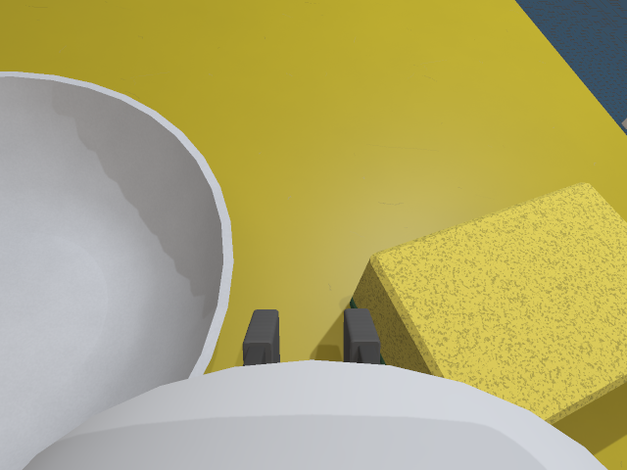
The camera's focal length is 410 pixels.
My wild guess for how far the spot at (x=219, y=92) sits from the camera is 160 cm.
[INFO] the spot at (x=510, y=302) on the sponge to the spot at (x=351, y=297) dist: 6 cm
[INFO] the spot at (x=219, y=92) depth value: 23 cm
